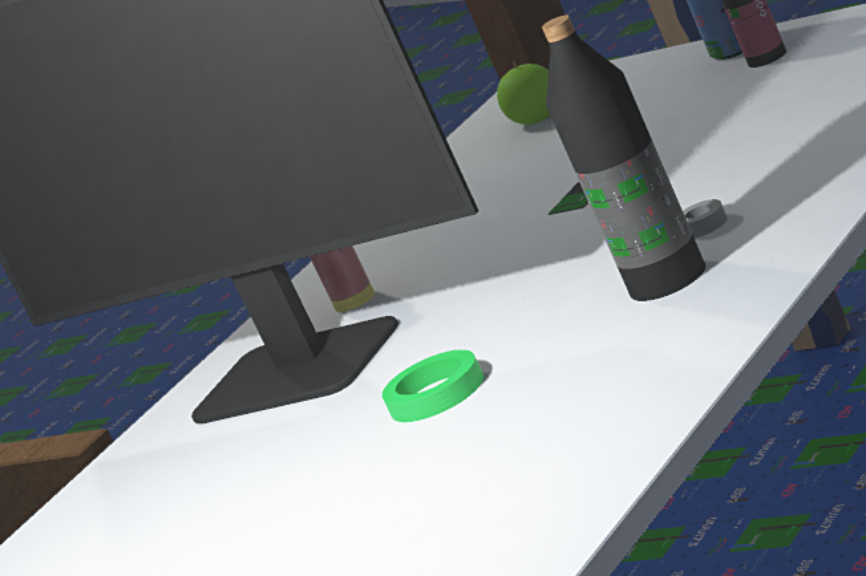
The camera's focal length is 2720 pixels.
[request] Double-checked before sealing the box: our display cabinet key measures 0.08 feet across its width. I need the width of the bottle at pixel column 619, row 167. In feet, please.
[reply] 0.3
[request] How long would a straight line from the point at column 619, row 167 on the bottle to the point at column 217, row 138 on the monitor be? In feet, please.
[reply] 1.6
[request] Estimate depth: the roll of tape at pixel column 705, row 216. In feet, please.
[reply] 9.8
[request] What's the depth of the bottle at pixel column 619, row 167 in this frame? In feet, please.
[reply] 9.3
